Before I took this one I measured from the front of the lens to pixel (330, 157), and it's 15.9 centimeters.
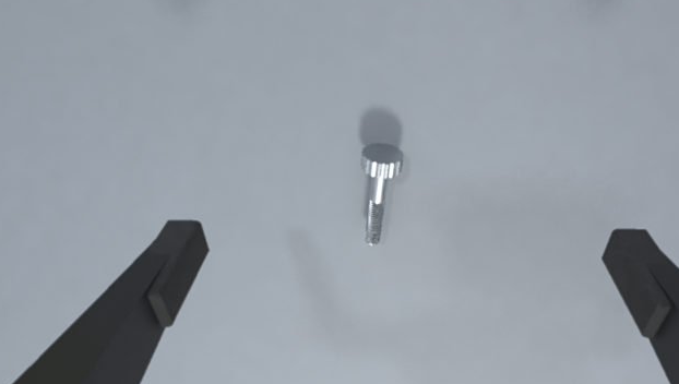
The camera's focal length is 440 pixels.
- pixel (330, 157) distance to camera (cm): 15.9
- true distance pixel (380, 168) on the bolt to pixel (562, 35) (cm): 6.9
